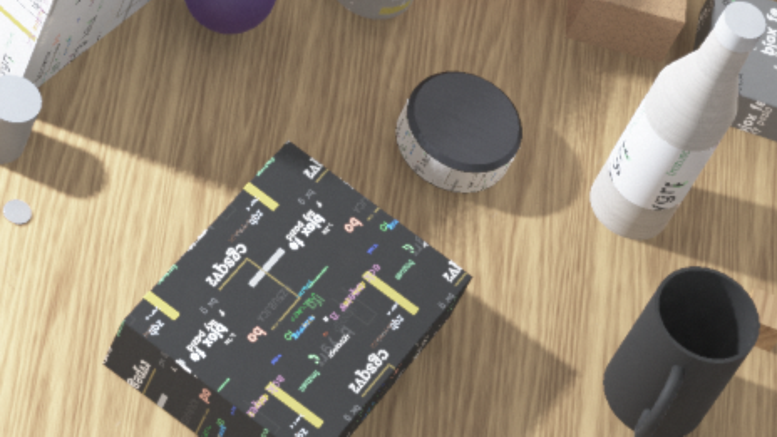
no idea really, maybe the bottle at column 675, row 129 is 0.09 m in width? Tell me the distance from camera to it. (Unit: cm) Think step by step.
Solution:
Physical size ≈ 5.7 cm
Edges: (647, 97), (718, 140)
Size in the image = √((718 − 647)² + (140 − 97)²) = 83 px
Focal length ≈ 4050 px
Depth = focal length × physical size / size in the image = 4050 × 5.7 / 83 = 278.1 cm
